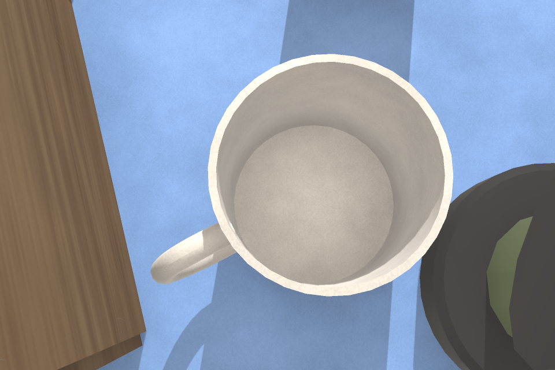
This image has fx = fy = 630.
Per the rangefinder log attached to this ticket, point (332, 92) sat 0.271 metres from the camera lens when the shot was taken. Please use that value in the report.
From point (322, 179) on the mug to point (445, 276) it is 0.08 metres.
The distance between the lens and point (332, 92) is 0.271 metres.
